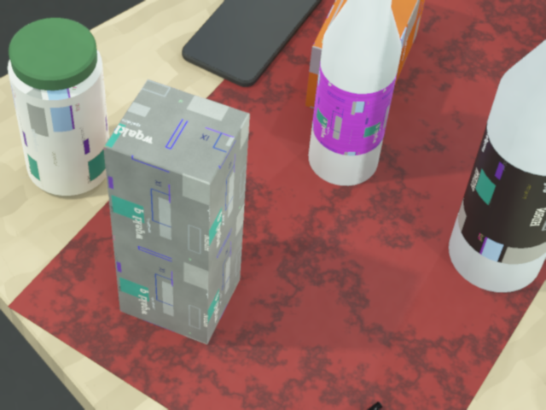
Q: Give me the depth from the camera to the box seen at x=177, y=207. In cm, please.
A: Looks like 72.3 cm.
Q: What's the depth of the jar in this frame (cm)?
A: Somewhere near 83 cm.
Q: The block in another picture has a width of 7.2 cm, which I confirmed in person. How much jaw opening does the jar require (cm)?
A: 6.8 cm
